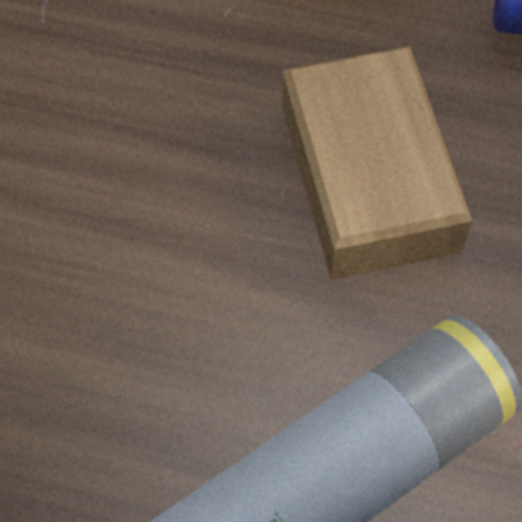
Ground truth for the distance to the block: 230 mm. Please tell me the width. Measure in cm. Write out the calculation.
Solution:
Distance = 23.0 cm (as stated)
Edge pixels: (304, 181), (442, 141)
Apparent size = √((442 − 304)² + (181 − 141)²) = 144 px
Focal length ≈ 1170 px
Actual size = distance × apparent size ÷ focal length = 23.0 × 144 ÷ 1170 = 2.8 cm
